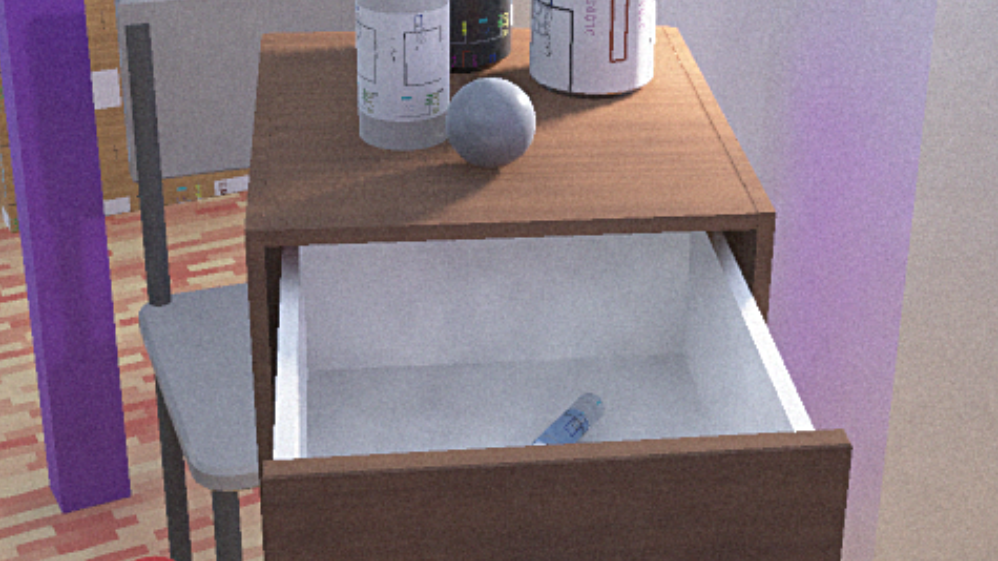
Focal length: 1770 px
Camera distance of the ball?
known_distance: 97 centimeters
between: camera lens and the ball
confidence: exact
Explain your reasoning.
Depth = 97.0 cm (from the question)
Answer: 97.0 cm
